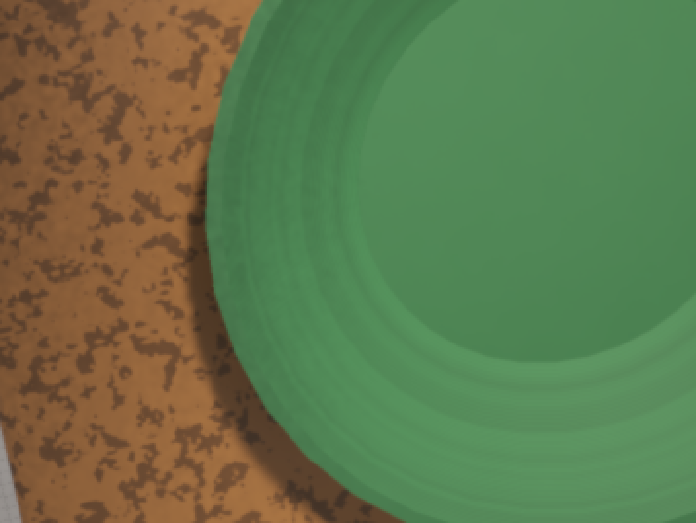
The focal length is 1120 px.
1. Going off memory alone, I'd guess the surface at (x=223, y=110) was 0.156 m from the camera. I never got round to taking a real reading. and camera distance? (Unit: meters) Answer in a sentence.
The z-distance from the camera to the surface at (x=223, y=110) is 0.203 m.
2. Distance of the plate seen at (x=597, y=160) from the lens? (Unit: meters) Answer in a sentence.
The camera is separated from the plate seen at (x=597, y=160) by 0.244 m.
